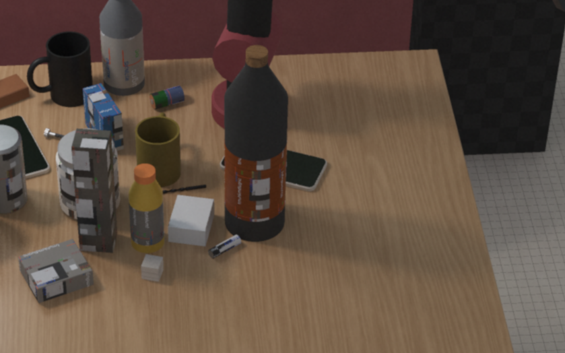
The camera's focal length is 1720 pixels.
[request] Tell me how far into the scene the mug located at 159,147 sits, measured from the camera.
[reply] 2.51 m
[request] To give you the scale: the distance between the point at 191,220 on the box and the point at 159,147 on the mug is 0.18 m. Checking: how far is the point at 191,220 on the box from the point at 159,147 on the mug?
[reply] 0.18 m
